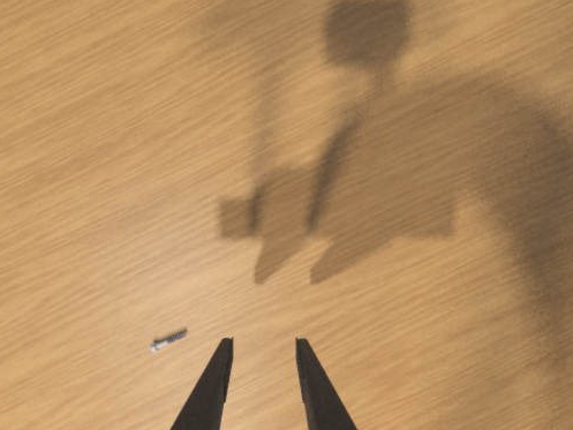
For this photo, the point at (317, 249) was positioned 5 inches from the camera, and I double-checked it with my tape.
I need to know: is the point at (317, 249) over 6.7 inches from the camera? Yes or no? no
